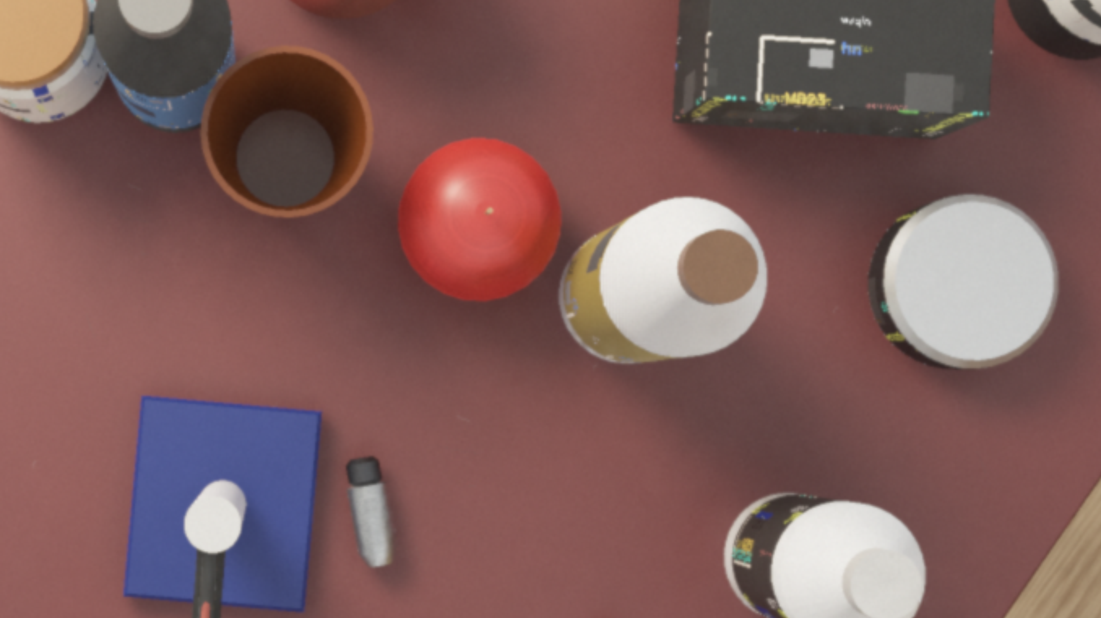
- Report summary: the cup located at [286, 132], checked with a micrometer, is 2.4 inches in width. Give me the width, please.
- 2.4 inches
